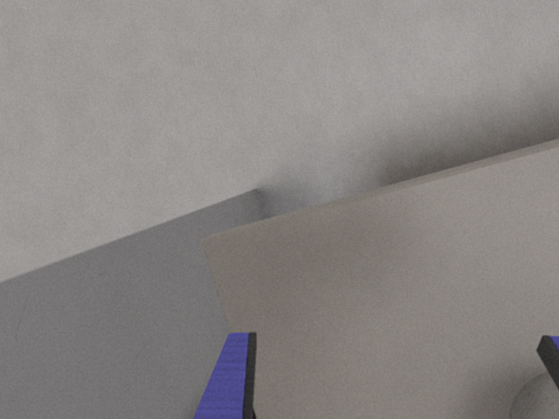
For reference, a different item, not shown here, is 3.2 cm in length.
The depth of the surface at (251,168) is 95 cm.
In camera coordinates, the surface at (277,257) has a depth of 30.8 cm.
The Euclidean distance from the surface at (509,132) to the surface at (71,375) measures 76.9 cm.
